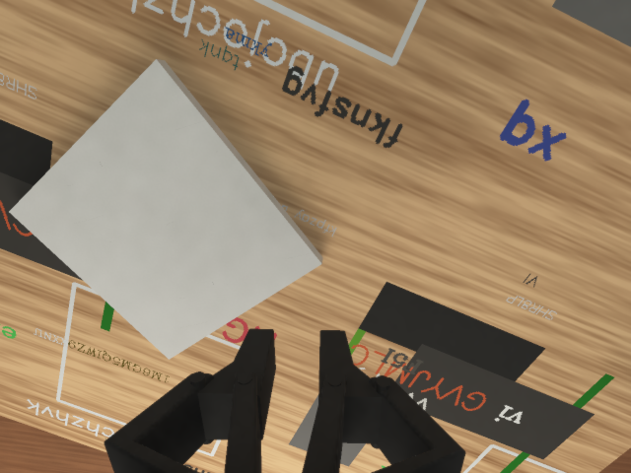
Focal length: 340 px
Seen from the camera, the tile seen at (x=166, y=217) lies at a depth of 0.16m.
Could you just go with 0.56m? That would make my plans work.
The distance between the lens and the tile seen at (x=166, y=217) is 0.16m.
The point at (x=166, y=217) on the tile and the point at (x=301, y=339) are 0.09m apart.
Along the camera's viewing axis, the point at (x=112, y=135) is 0.14m out.
